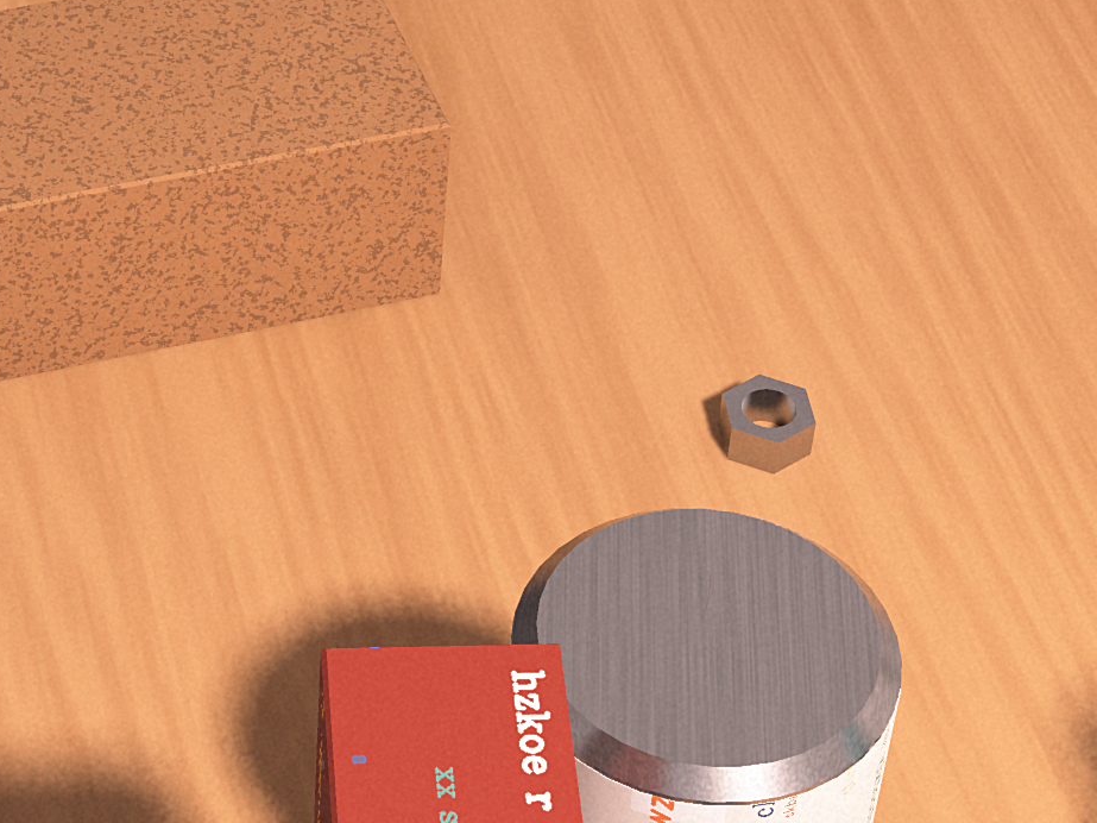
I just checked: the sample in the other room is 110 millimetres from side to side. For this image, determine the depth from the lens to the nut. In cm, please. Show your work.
Actual size ≈ 2.1 cm
Edges: (720, 409), (812, 438)
Size in pixels = √((812 - 720)² + (438 - 409)²) = 96 px
Focal length ≈ 3500 px
Depth = focal length × actual size / size in pixels = 3500 × 2.1 / 96 = 76.6 cm
